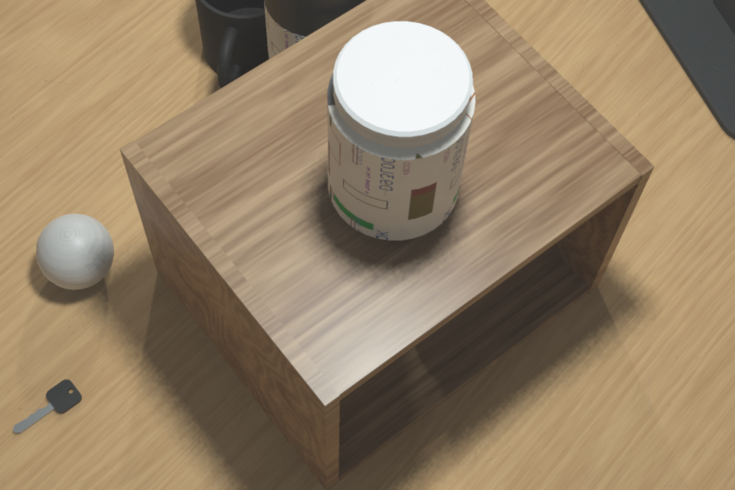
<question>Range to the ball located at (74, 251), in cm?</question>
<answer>85.4 centimeters</answer>
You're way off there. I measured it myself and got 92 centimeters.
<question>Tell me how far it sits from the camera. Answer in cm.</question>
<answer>92 centimeters</answer>
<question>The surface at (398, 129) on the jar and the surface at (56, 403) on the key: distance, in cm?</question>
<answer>41 centimeters</answer>
